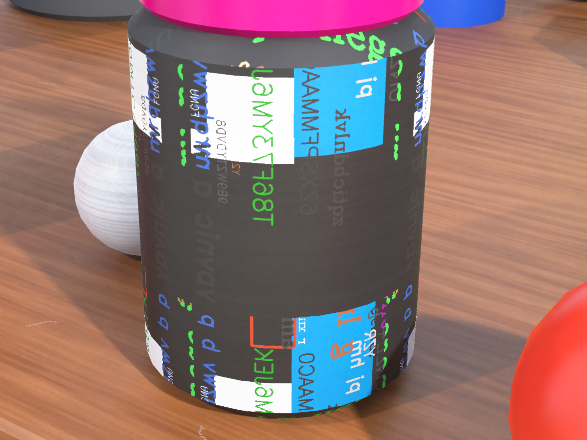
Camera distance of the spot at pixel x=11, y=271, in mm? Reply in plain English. Depth: 336 mm.
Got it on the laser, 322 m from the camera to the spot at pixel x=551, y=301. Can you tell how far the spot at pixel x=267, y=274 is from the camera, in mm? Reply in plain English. That's 244 mm.
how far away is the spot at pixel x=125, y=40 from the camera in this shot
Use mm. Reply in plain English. I'd say 566 mm.
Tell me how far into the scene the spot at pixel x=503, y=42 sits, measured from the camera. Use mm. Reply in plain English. Somewhere near 567 mm.
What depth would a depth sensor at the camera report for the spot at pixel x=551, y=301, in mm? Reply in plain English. About 322 mm, going by the photo. Is 322 m a typo?
